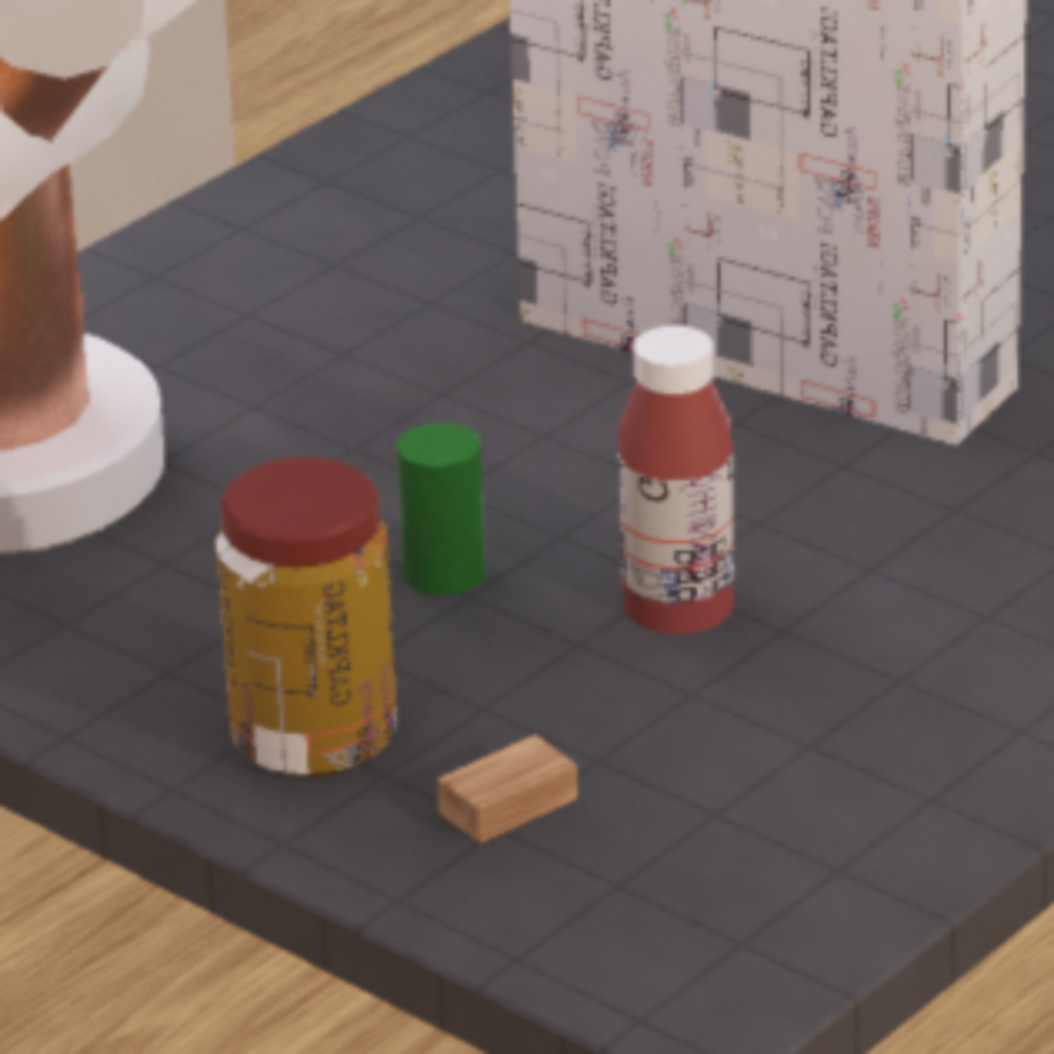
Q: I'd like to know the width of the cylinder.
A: 0.03 metres
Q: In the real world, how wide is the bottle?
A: 0.04 metres
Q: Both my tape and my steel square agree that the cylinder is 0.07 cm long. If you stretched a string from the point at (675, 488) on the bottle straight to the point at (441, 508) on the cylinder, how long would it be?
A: 0.1 metres
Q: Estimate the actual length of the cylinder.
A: 0.07 cm can't be right. It looks like about 0.07 metres.
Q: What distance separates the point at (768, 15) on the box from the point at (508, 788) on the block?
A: 0.38 metres
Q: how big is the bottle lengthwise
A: 0.13 metres
